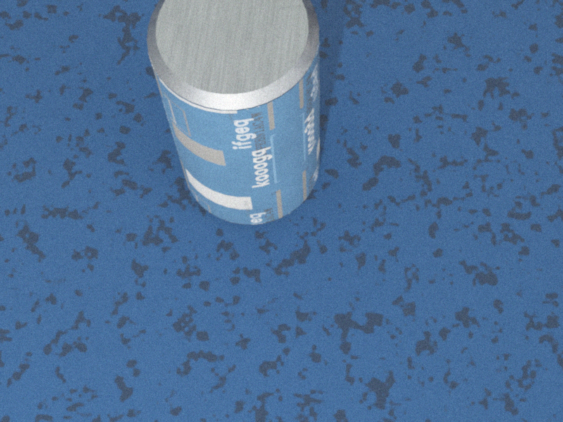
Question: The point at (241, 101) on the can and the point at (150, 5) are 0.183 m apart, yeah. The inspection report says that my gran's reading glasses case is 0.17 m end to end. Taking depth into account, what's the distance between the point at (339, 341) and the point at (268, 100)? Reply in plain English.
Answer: 0.135 m

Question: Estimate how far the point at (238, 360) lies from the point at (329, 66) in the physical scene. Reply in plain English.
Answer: I get 0.159 m.

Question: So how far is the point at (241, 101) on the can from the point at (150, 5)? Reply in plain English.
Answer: 0.183 m

